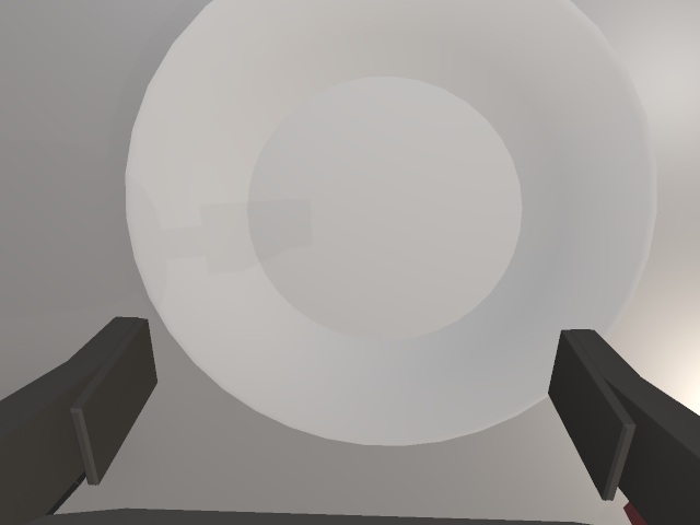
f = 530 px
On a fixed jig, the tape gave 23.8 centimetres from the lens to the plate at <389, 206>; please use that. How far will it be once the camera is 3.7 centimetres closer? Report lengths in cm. 20.1
